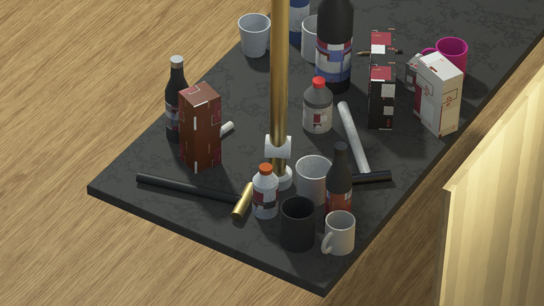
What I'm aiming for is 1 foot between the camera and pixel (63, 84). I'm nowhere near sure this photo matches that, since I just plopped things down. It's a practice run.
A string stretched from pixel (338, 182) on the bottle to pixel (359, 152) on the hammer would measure 1 foot.
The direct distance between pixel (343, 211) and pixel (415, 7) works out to 3 feet.
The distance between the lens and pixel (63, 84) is 18 feet.
